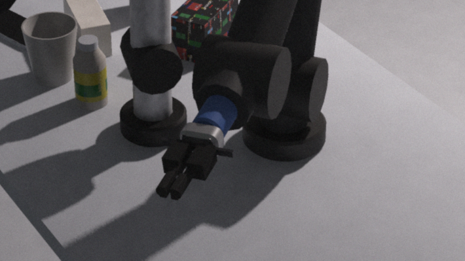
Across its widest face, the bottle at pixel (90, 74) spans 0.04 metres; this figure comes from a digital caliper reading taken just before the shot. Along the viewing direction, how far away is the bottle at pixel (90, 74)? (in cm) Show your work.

Physical size = 4.0 cm, as given
Edge pixels: (73, 73), (106, 71)
Size in pixels = √((106 - 73)² + (73 - 71)²) = 33 px
Focal length ≈ 1330 px
Distance = focal length × physical size / size in pixels = 1330 × 4.0 / 33 = 161.2 cm
